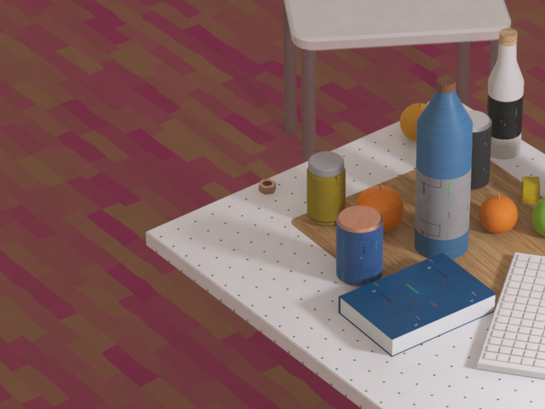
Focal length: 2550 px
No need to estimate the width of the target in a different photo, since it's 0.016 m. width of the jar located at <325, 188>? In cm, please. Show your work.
Distance ≈ 413.6 cm
Endpoints: (307, 188), (345, 188)
Span in pixels = 345 − 307 = 38 px
Actual span = distance × span in pixels ÷ focal length = 413.6 × 38 ÷ 2550 = 6.2 cm
